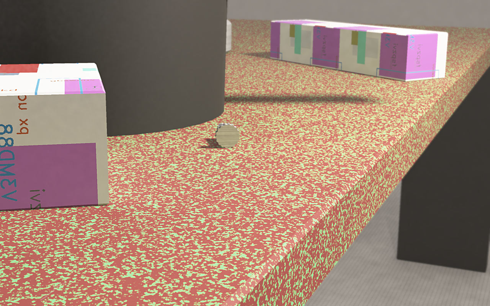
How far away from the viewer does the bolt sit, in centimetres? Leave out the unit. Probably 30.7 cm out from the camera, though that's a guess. 36.1
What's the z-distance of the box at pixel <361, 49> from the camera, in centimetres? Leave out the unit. 62.9
